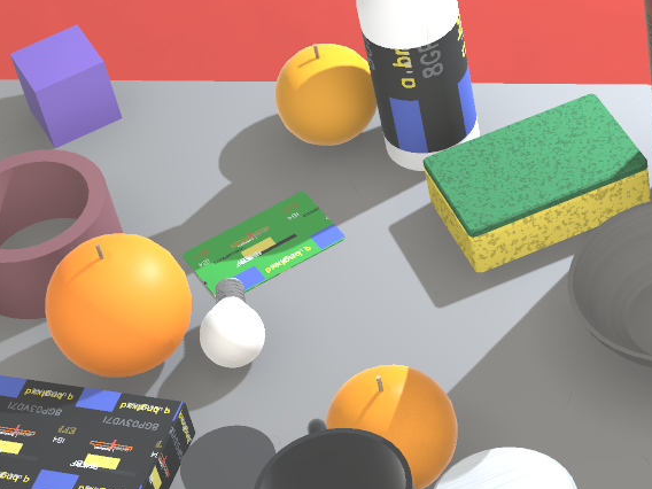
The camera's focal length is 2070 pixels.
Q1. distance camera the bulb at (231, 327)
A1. 1.15 m

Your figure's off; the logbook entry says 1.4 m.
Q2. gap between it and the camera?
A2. 1.4 m

